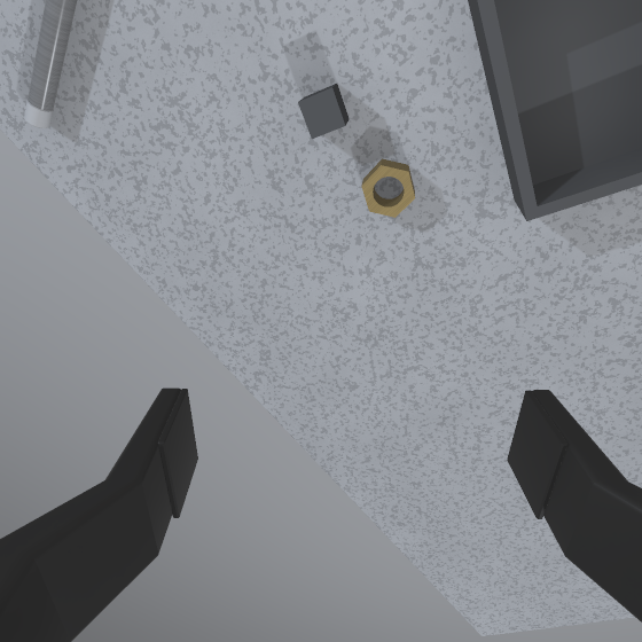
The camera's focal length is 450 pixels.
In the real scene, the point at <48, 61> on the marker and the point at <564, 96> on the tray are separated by 0.324m, point to point.
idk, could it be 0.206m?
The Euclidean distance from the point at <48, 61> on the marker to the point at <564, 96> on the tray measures 0.324m.
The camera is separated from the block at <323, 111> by 0.277m.
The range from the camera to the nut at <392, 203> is 0.314m.
